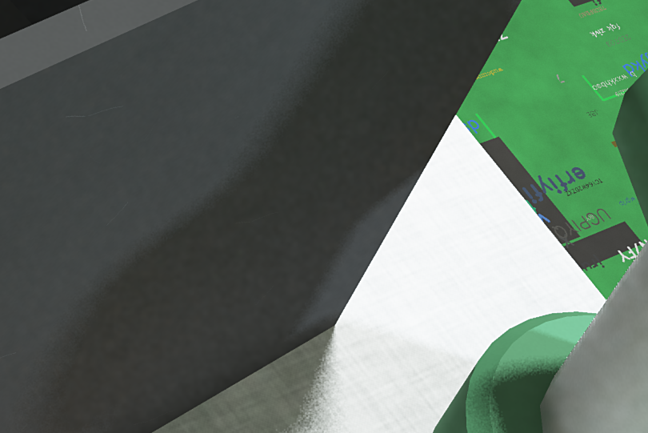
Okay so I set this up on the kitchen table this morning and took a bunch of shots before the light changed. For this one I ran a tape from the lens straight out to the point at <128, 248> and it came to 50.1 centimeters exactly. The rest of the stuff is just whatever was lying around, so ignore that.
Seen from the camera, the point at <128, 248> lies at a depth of 50.1 centimeters.
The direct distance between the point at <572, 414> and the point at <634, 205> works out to 145.9 centimeters.
